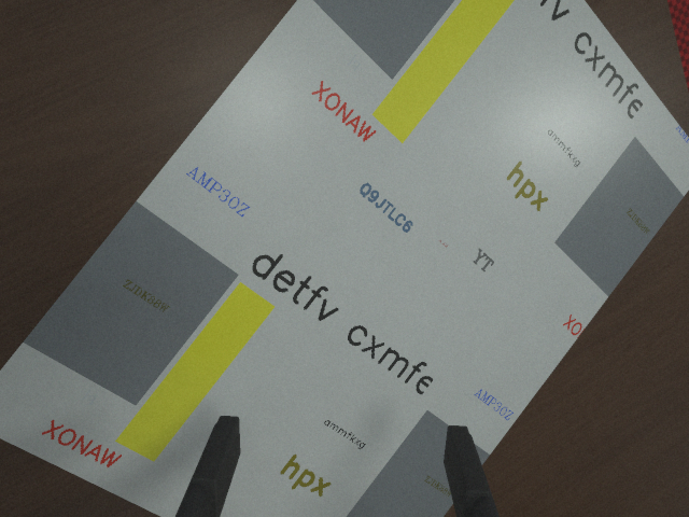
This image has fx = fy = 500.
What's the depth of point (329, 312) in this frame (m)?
0.22 metres
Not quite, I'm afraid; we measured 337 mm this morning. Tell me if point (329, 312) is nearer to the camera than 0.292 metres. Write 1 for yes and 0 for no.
0
